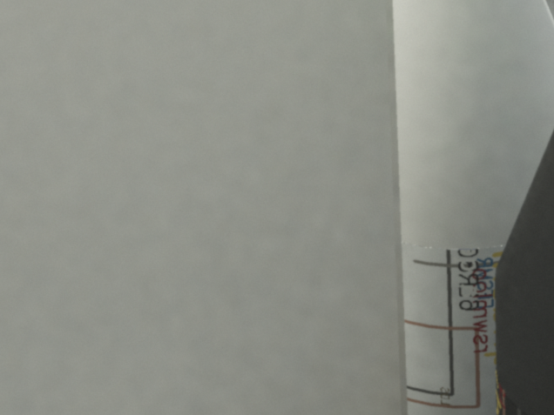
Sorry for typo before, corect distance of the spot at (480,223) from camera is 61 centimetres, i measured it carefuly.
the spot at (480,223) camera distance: 61 centimetres
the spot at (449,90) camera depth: 60 centimetres
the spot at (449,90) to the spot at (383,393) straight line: 6.7 centimetres
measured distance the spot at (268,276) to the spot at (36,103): 6.9 centimetres
